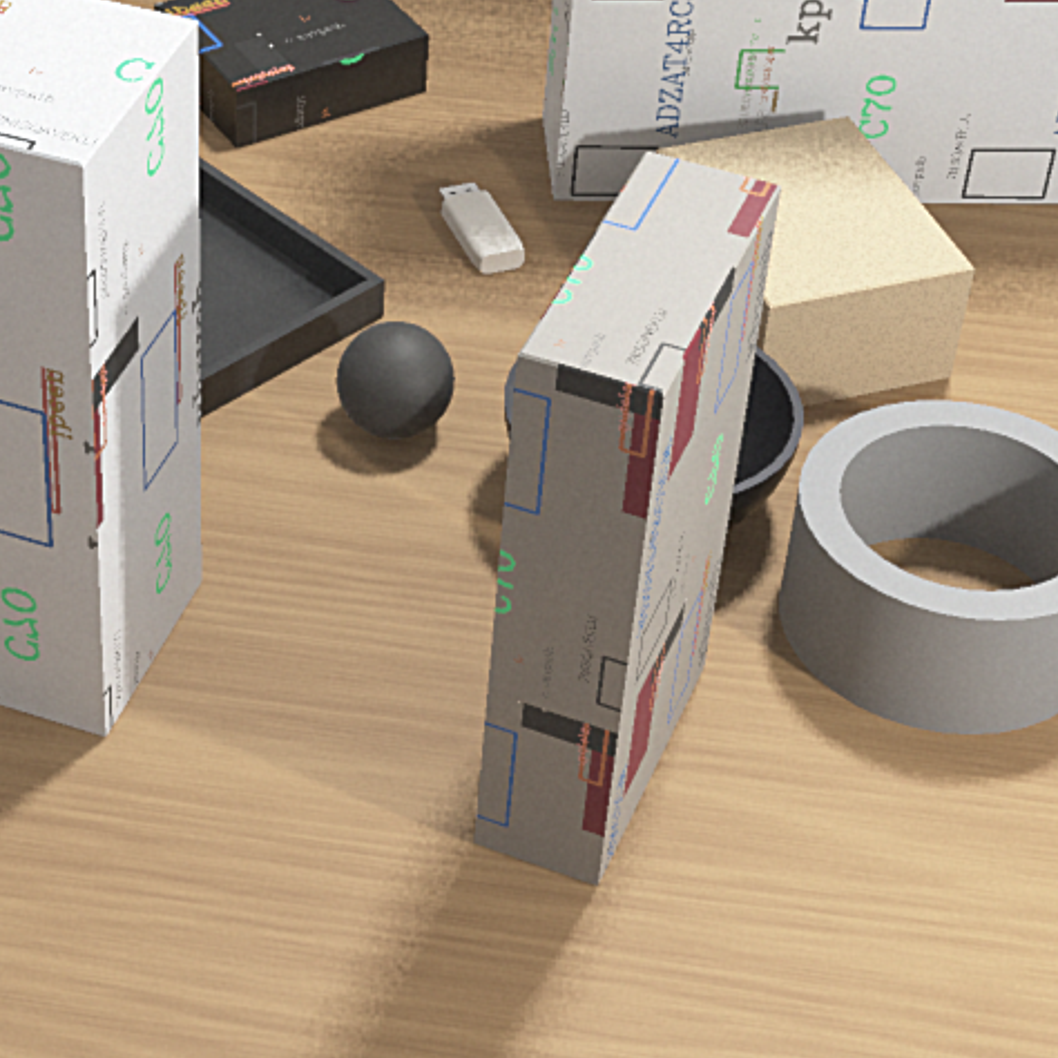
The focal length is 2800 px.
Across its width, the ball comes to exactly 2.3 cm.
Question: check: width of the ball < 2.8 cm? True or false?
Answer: True

